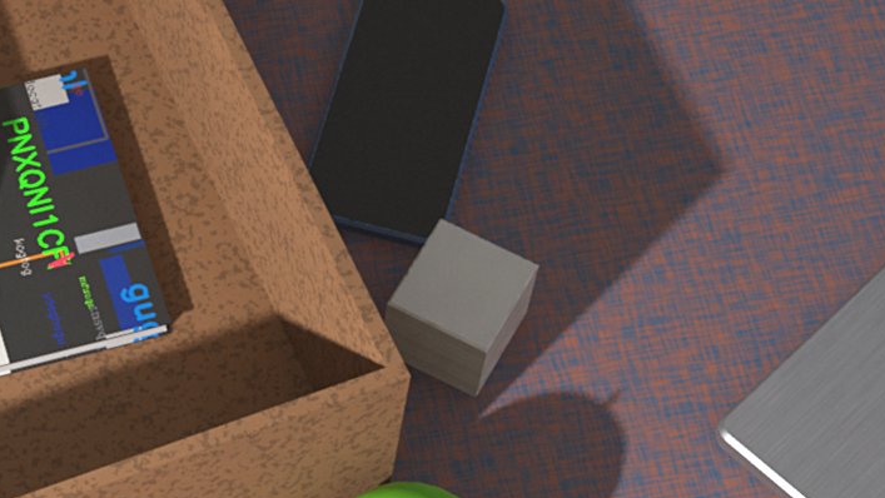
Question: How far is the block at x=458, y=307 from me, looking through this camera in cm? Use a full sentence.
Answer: The distance from the camera to the block at x=458, y=307 is 101.1 cm.

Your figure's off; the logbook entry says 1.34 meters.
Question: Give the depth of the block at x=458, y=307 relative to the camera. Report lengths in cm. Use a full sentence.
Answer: Seen from the camera, the block at x=458, y=307 lies at a depth of 134 cm.

